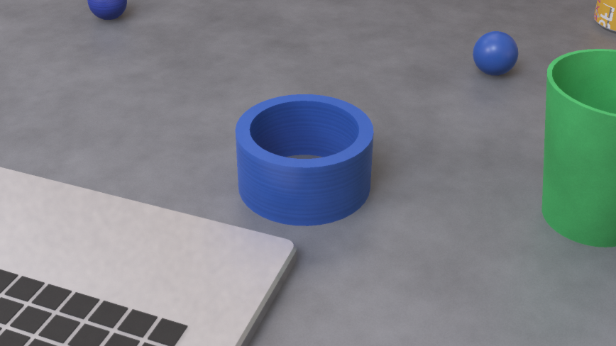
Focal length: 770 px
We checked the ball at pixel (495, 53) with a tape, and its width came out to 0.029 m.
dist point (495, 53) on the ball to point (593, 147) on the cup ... 0.175 m
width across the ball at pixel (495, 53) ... 0.029 m
